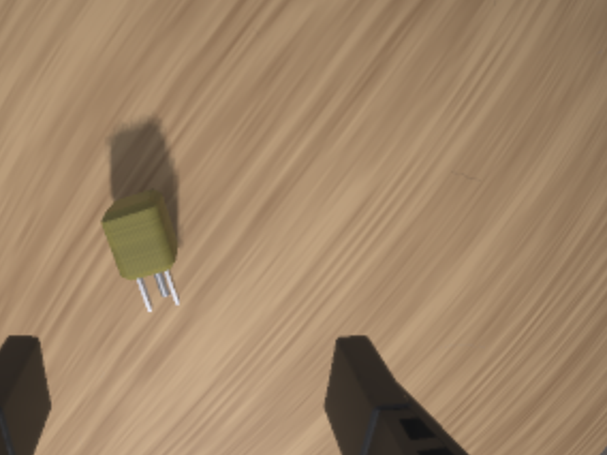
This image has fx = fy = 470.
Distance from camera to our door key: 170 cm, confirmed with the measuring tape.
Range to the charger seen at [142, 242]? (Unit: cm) 17.7 cm
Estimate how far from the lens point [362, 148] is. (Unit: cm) 21.9 cm
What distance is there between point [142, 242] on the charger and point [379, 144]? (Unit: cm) 11.8 cm
